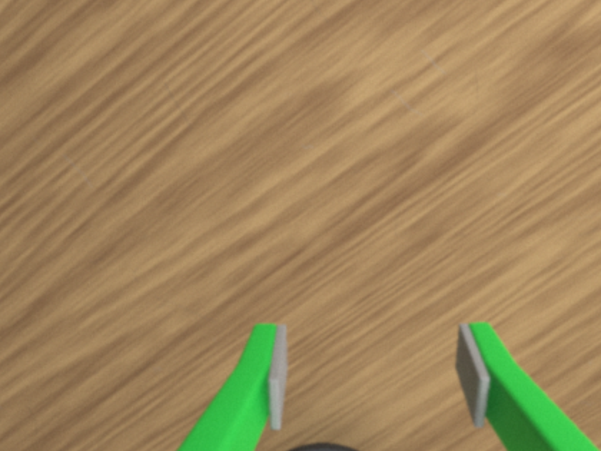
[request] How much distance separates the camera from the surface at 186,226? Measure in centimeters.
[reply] 29.8 cm or so.
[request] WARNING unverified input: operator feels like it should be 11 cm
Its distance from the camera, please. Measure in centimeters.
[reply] It's about 29.8 cm away.
